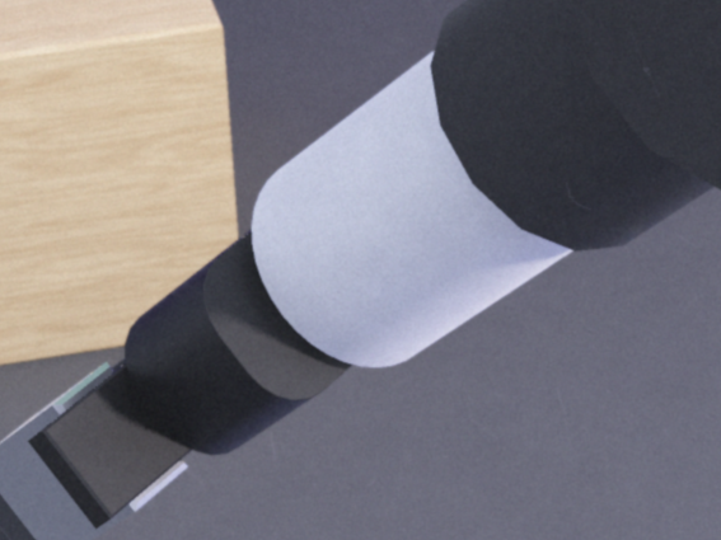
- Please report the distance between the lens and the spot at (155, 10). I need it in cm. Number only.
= 286.9
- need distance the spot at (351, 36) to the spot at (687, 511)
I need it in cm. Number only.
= 89.4
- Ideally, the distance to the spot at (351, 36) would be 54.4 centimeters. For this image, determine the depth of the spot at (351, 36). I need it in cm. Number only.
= 347.3
